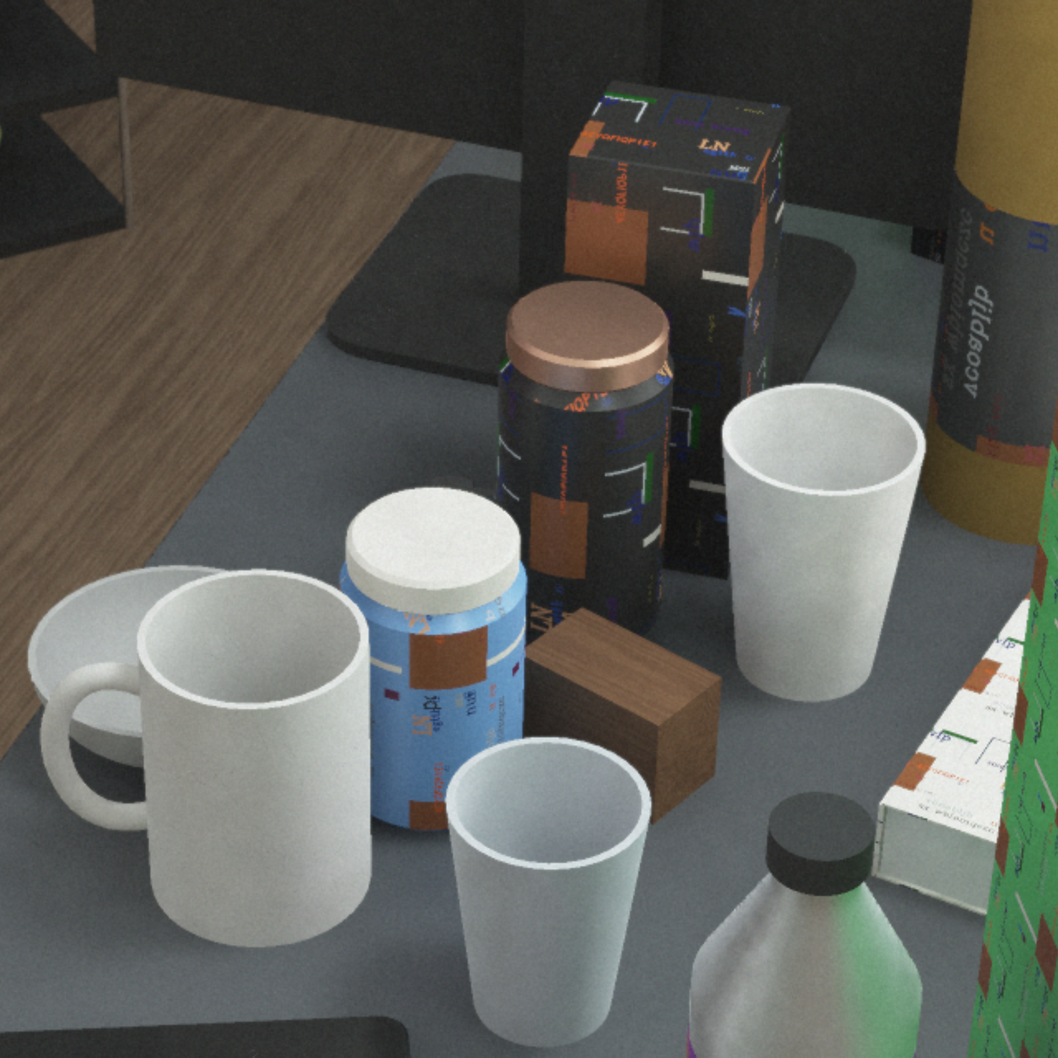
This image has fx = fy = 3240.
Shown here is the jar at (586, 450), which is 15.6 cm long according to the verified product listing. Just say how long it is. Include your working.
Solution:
Physical size ≈ 15.6 cm (as stated)
No estimate is needed, so the answer is 15.6 cm.
